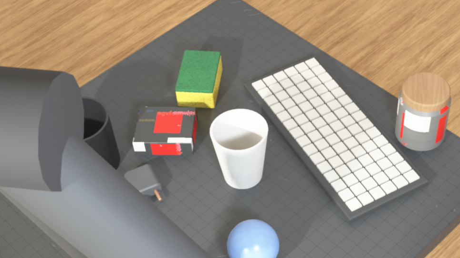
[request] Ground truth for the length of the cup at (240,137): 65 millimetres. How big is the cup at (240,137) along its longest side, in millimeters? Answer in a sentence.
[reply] I'll go with the given 65 millimetres.
